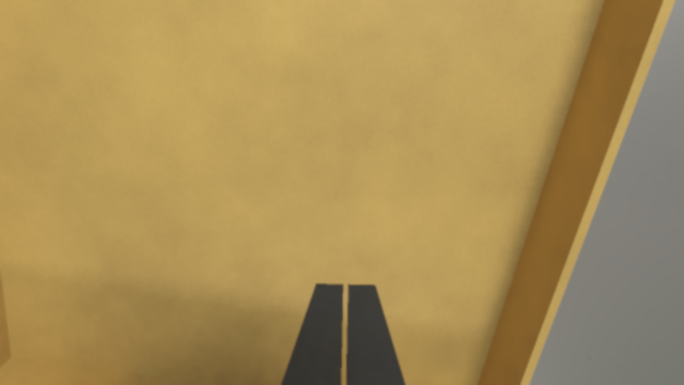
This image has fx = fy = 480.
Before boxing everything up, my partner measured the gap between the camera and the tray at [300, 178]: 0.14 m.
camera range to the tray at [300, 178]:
0.14 m
